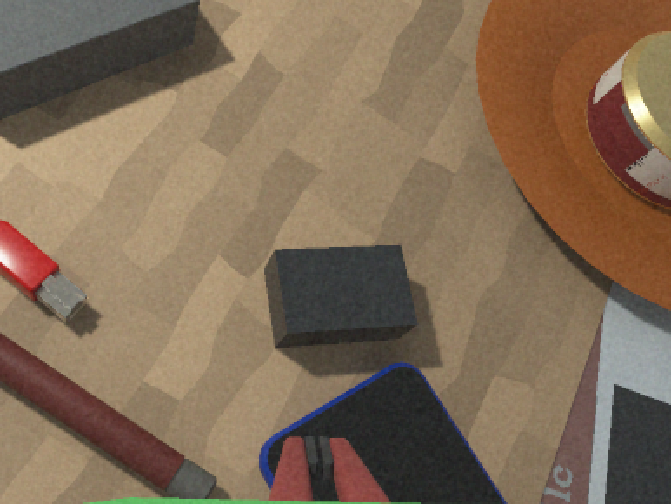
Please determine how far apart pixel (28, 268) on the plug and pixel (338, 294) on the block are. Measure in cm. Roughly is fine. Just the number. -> 12
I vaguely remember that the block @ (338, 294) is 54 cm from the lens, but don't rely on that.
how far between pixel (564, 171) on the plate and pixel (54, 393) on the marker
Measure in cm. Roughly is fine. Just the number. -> 25
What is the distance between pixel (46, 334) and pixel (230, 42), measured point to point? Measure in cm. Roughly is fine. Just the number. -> 16
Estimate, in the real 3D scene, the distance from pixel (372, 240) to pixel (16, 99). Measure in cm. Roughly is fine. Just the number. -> 16
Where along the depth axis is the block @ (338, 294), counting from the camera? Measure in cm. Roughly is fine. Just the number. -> 26
